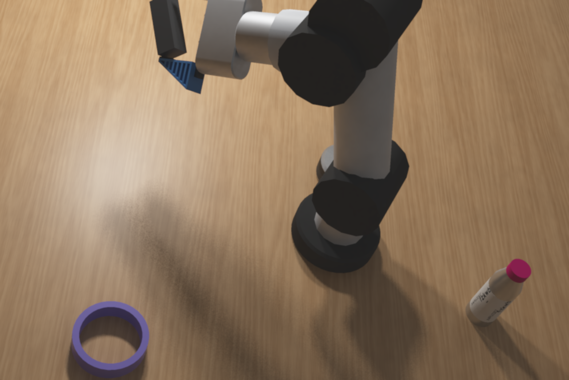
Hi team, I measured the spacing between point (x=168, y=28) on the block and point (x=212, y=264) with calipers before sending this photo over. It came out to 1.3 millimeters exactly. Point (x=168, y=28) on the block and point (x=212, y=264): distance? 1.3 millimeters can't be right. It looks like about 323 millimeters.
